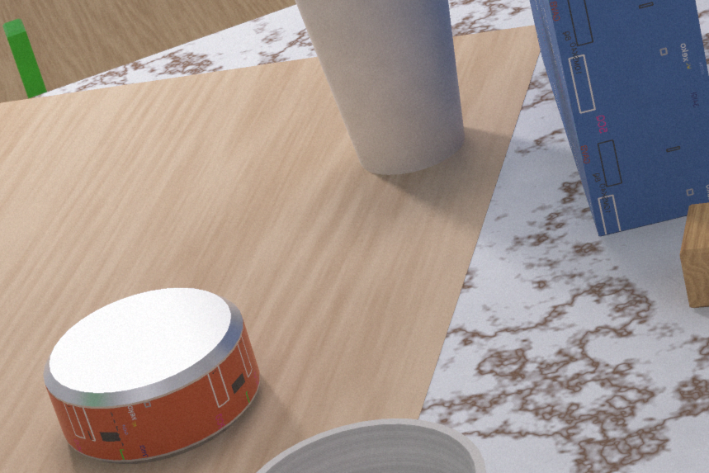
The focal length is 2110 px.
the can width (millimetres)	83
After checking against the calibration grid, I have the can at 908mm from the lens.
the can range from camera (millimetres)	908
